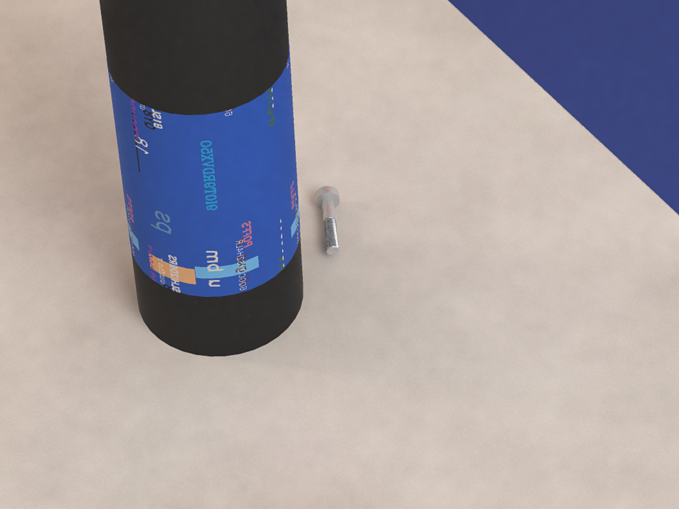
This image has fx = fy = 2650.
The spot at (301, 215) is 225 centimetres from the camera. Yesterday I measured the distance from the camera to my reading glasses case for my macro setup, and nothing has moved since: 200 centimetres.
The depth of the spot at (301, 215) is 225 centimetres.
